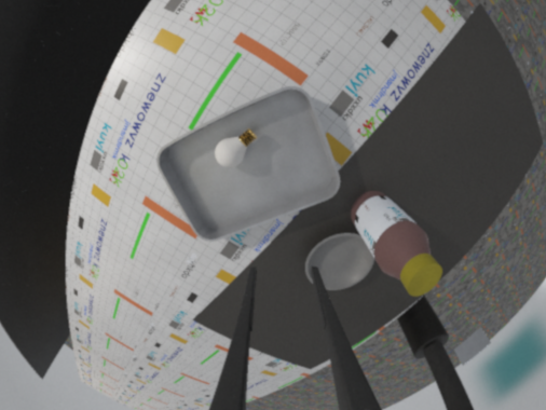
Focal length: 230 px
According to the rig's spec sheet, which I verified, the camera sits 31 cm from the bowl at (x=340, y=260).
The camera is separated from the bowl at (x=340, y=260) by 31 cm.
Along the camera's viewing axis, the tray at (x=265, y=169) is 26.1 cm out.
